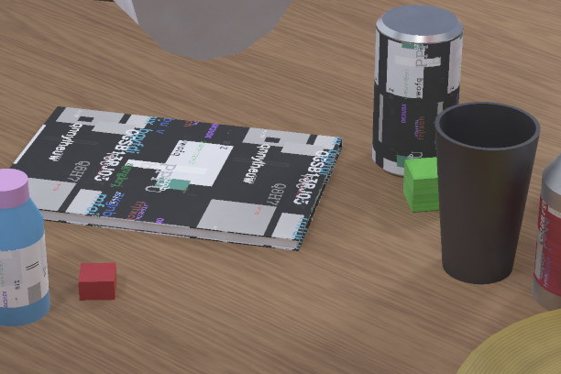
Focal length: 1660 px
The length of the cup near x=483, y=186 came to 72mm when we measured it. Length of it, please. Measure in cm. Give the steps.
True size ≈ 7.2 cm (given)
There's nothing to calculate: the length is 7.2 cm.
